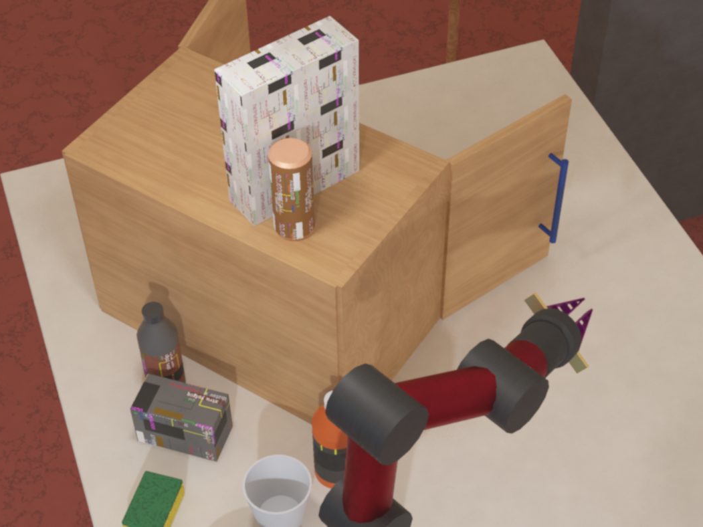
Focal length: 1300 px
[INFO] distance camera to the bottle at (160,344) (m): 1.82
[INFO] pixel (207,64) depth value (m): 1.9
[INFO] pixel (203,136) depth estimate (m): 1.79
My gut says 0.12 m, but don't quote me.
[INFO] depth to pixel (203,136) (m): 1.79
